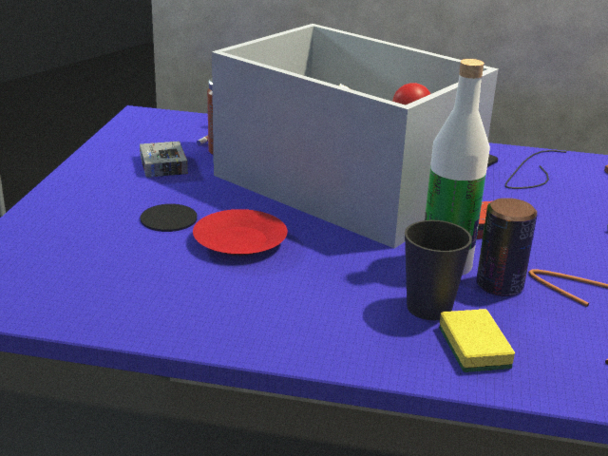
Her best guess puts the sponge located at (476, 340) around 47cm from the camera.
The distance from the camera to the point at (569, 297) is 117cm.
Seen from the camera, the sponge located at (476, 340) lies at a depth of 103cm.
